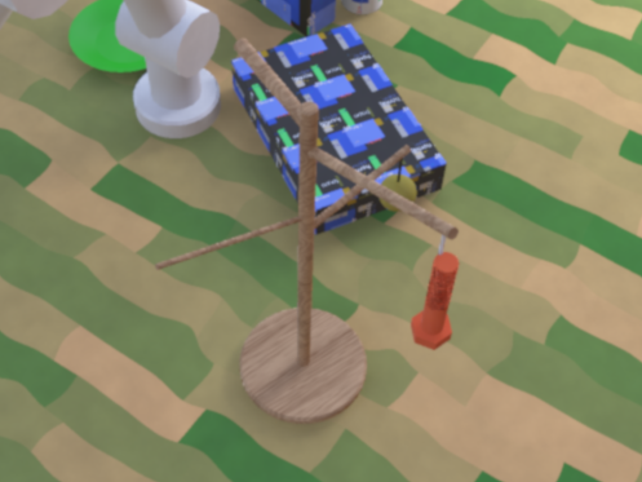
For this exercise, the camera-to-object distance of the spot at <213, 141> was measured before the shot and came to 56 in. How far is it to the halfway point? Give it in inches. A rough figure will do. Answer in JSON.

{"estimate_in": 28}

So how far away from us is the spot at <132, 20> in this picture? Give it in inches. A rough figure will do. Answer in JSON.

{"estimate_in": 51}

